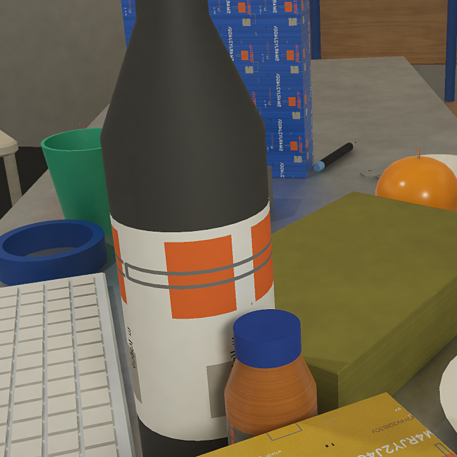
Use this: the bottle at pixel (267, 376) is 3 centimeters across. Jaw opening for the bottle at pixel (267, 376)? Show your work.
Actual span ≈ 3.0 cm (from the question)
No estimate is needed, so the answer is 3.0 cm.
